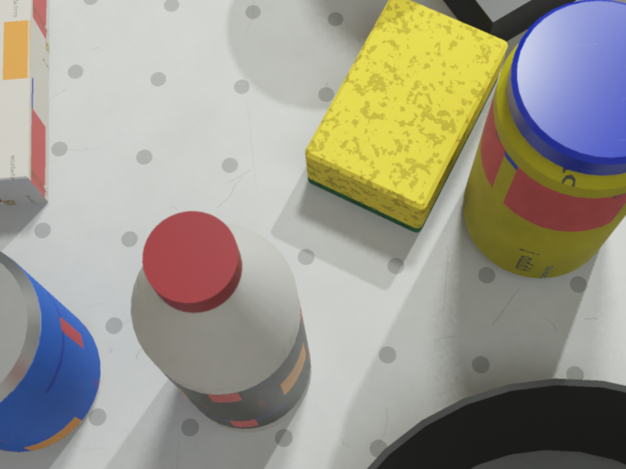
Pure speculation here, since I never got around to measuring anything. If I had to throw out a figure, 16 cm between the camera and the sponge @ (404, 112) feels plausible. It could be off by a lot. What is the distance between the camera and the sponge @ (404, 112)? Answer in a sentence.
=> Along the camera's viewing axis, the sponge @ (404, 112) is 49.9 cm out.
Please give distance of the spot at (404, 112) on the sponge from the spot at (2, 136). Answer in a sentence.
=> The segment joining the spot at (404, 112) on the sponge and the spot at (2, 136) has a length of 19.9 cm.
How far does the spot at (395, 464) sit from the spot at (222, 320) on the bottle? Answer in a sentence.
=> Between the spot at (222, 320) on the bottle and the spot at (395, 464), the distance is 14.8 cm.
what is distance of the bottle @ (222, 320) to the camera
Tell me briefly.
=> The bottle @ (222, 320) is at a depth of 33.8 cm.
